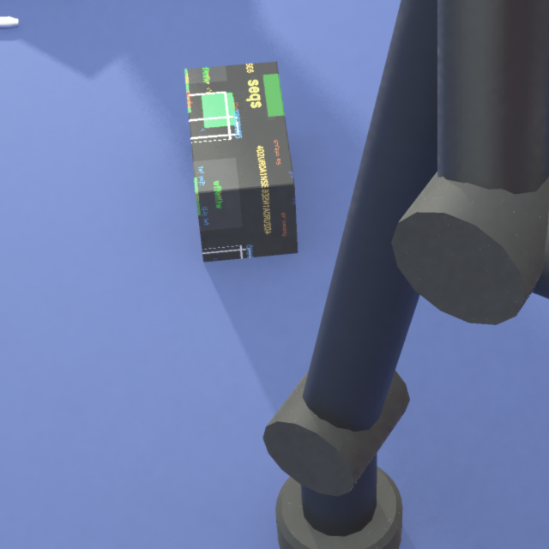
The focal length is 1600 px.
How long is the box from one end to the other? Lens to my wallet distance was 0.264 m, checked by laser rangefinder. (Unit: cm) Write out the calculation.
Distance from the camera ≈ 120.5 cm
Endpoints: (233, 65), (251, 256)
Size in the image = √((251 − 233)² + (256 − 65)²) = 192 px
Actual size = distance from the camera × size in the image / focal length = 120.5 × 192 / 1600 = 14.5 cm
